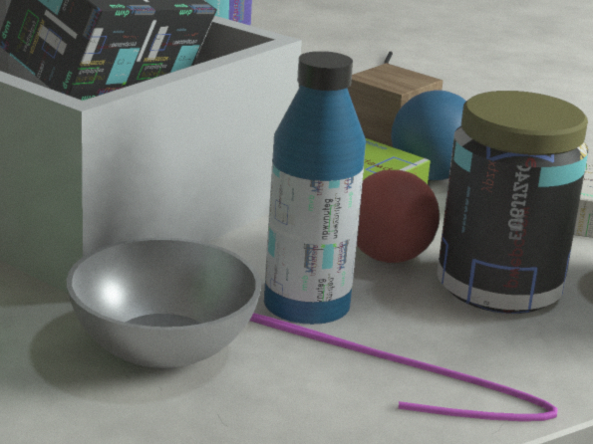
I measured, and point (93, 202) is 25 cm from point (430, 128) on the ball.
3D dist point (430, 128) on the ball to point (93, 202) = 25 cm
